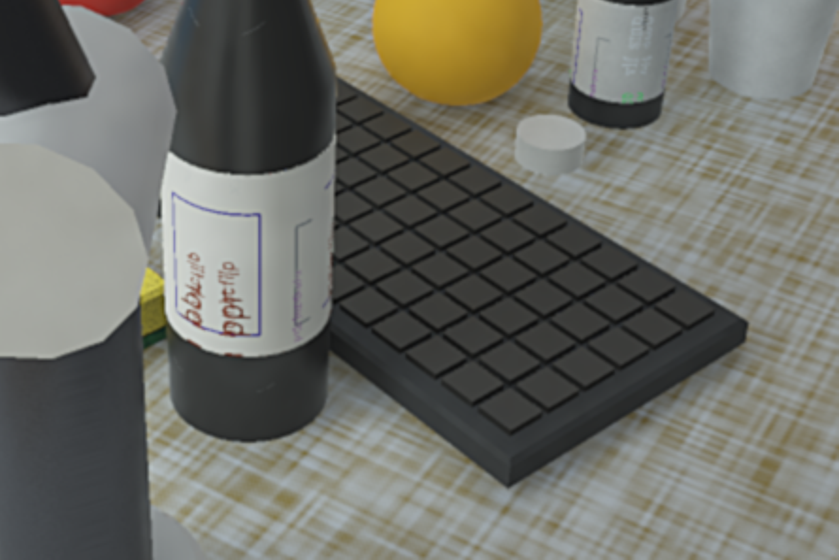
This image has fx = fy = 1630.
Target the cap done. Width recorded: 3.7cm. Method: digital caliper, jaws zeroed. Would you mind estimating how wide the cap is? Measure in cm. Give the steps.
Actual size = 3.7 cm (as stated)
There's nothing to calculate: the width is 3.7 cm.
